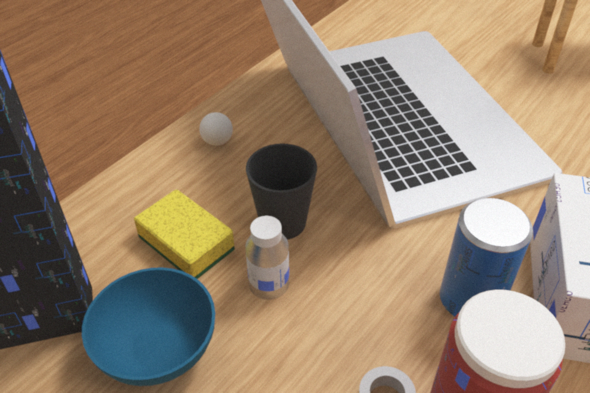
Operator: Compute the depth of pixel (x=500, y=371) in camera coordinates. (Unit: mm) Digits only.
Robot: 455
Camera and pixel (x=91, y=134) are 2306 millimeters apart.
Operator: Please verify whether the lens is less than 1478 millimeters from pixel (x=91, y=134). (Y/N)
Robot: N
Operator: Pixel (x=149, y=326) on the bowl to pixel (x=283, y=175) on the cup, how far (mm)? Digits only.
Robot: 222
